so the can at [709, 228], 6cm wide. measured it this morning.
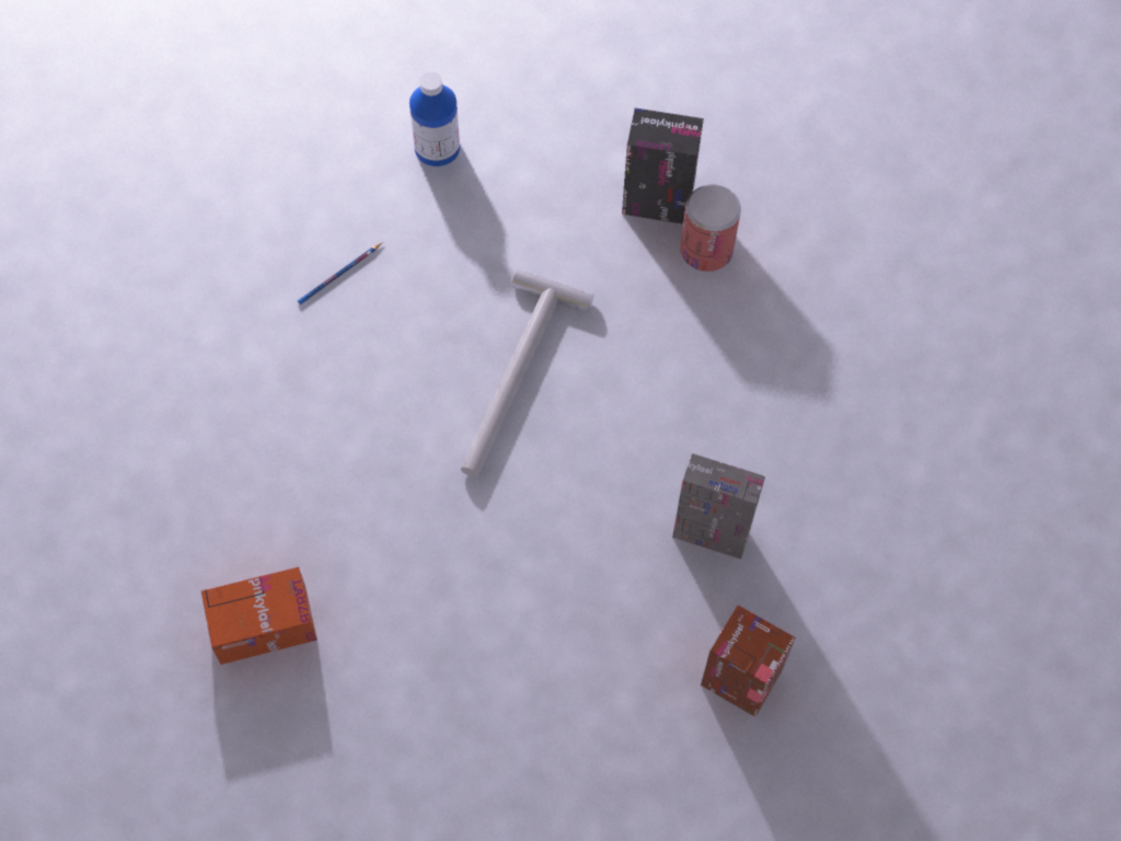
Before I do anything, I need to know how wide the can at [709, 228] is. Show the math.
True size ≈ 6.0 cm (given)
Answer: 6.0 cm
